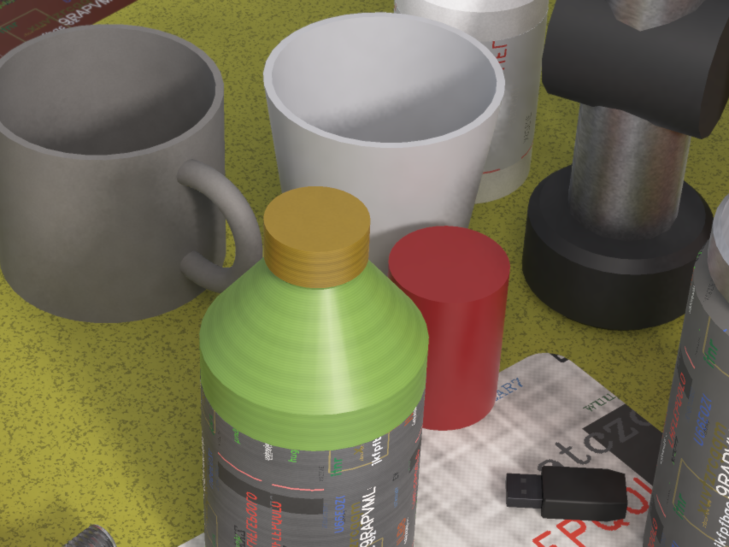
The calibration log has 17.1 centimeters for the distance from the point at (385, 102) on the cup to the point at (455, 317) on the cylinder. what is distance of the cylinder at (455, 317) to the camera The camera is 89.4 centimeters from the cylinder at (455, 317).
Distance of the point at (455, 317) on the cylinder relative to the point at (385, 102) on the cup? It comes to 17.1 centimeters.
